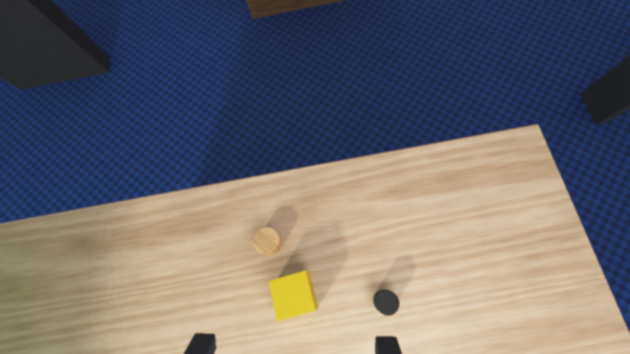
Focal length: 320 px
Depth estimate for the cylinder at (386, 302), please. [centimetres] 42.2 cm
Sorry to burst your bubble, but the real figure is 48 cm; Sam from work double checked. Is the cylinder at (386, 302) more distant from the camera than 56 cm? No
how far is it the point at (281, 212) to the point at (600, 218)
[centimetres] 160.1 cm
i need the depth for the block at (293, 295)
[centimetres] 47.5 cm
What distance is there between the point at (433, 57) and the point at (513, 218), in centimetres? 145.4 cm
